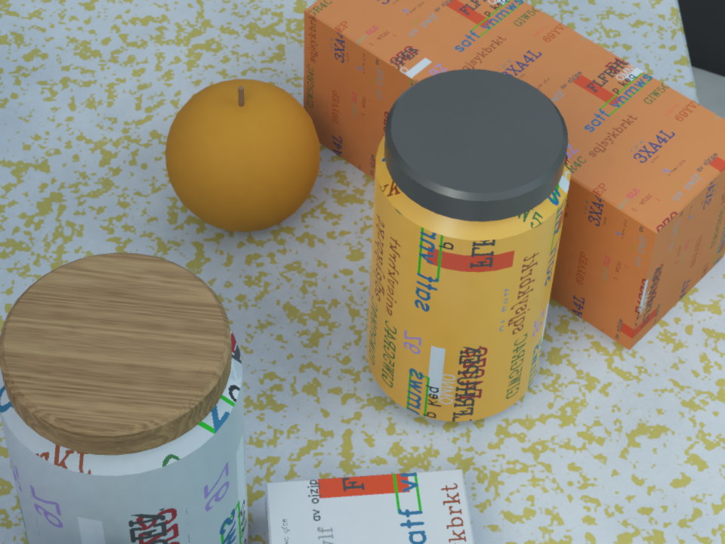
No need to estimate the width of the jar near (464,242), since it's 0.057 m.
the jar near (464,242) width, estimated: 0.057 m
